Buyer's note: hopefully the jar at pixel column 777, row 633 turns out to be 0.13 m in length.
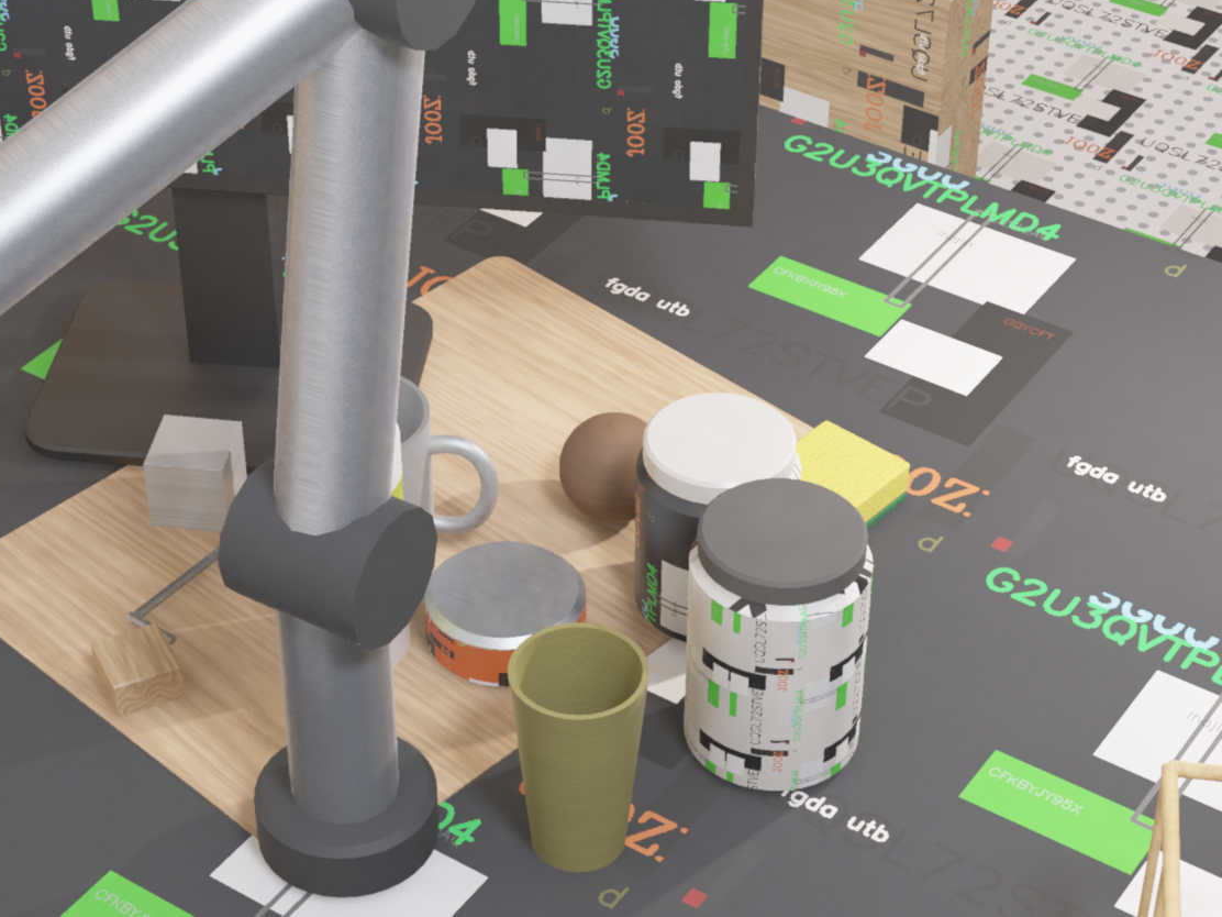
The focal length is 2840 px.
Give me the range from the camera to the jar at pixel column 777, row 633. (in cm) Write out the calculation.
Physical span: about 15.6 cm
Opposite edges: (772, 790), (784, 479)
Span in pixels = sqrt((784 - 772)^2 + (790 - 479)^2) = 311 px
Distance from the camera = focal length * physical span / span in pixels = 2840 * 15.6 / 311 = 142.5 cm
